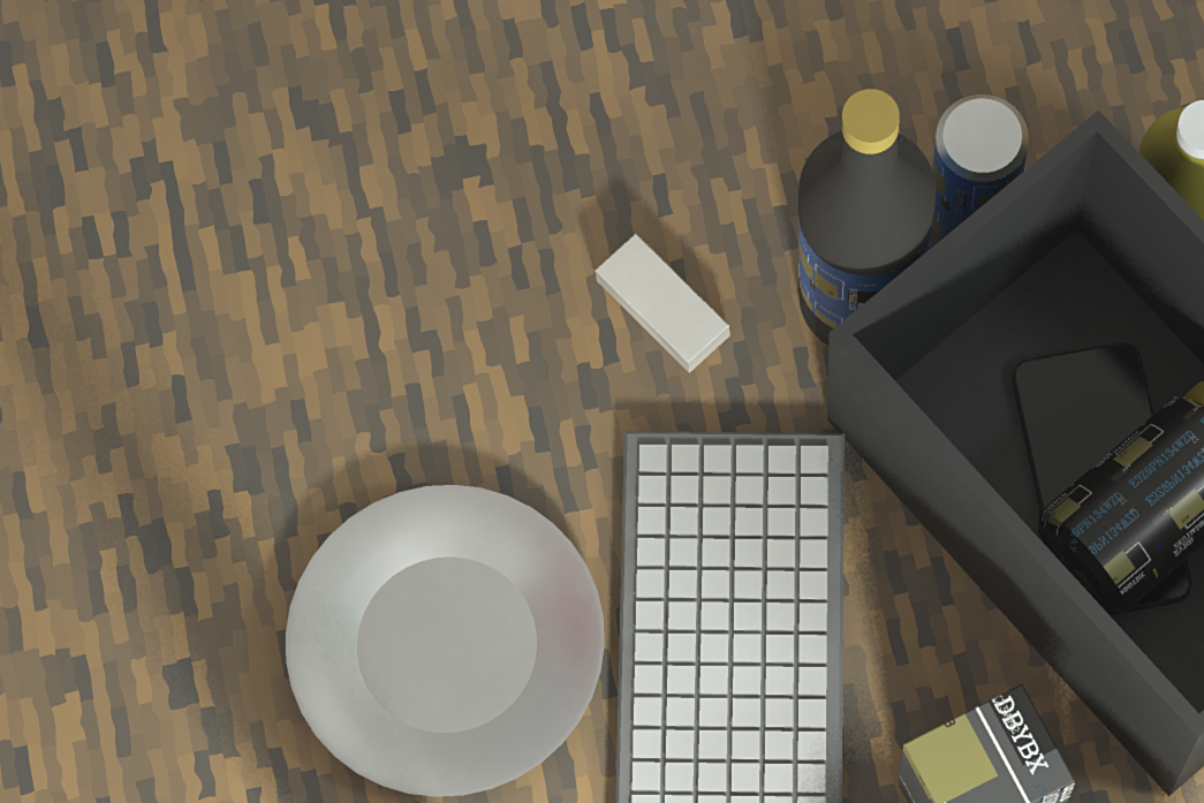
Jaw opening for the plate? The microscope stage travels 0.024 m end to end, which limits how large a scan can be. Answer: 0.18 m
